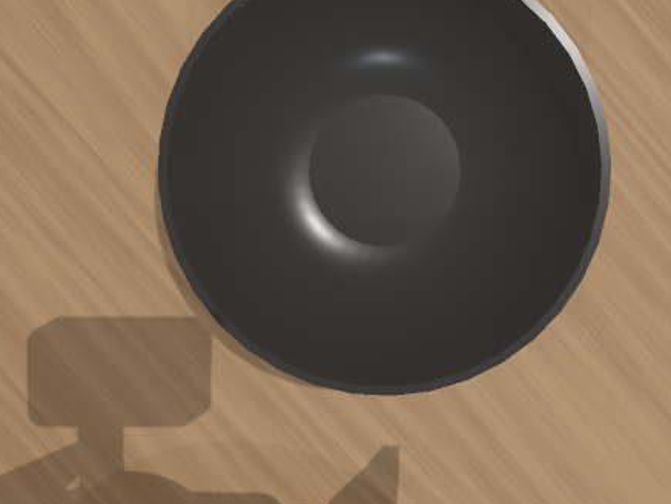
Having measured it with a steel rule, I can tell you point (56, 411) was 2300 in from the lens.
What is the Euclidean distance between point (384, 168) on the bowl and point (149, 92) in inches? 3.7 in
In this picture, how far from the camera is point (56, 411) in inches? It looks closer to 12.7 in, so I'd double-check that 2300 in.
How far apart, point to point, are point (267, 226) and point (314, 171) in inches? 1.1 in
